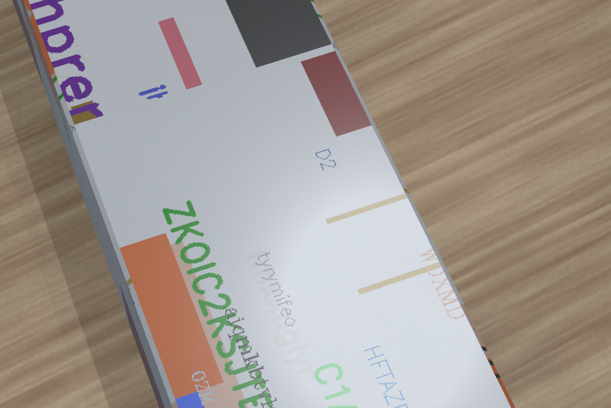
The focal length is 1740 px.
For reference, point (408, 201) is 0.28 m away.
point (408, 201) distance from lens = 0.28 m
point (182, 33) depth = 0.302 m
